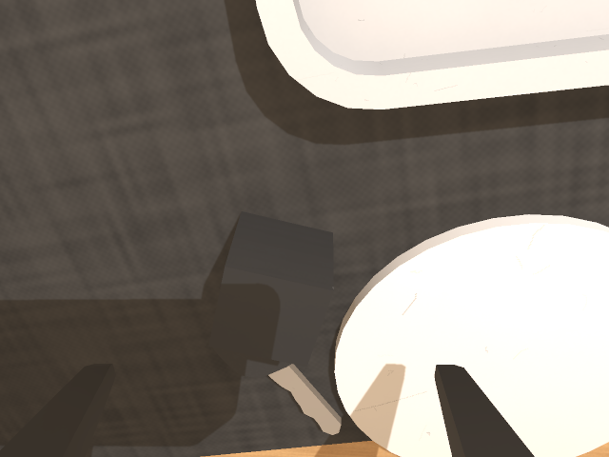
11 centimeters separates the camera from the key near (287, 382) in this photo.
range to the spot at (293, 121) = 8.2 centimeters
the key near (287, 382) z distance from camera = 11 centimeters
